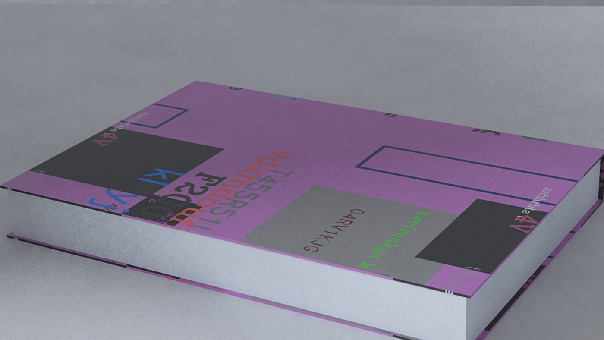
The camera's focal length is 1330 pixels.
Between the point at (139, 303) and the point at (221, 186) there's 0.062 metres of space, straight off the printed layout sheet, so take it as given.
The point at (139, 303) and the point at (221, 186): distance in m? 0.062 metres
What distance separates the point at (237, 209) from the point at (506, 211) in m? ~0.099 metres
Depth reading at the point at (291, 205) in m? ~0.497 metres
